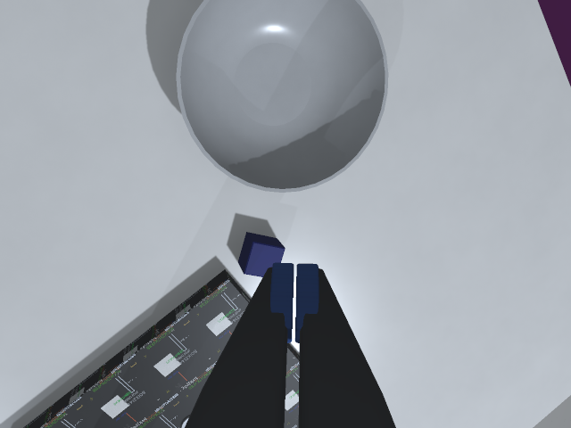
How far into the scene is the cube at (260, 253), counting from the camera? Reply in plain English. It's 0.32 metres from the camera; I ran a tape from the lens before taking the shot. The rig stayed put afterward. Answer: Using the given value, 0.32 metres.
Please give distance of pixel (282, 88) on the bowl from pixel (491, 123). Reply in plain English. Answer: 0.18 metres
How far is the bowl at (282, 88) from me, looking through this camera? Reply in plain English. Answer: Depth: 0.316 metres.
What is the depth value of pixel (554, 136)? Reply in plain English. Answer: Depth: 0.395 metres.
